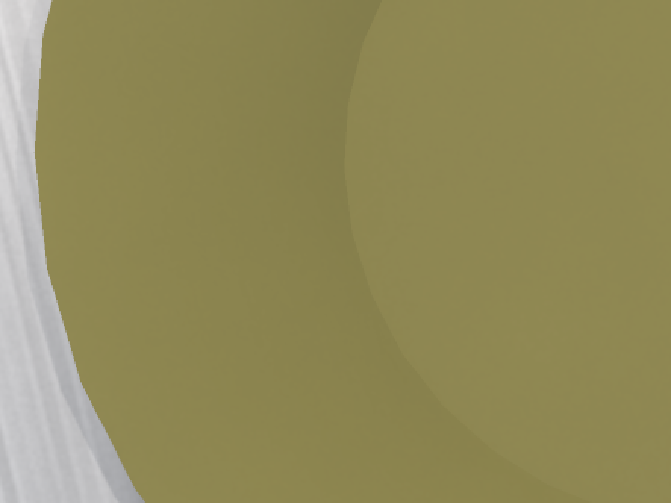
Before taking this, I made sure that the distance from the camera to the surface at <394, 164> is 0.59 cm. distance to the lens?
About 0.594 m, going by the photo. Is 0.59 cm a typo?
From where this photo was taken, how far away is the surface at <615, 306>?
Roughly 0.589 m
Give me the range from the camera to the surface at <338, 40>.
Roughly 0.596 m
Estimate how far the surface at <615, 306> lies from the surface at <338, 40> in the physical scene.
Roughly 0.043 m
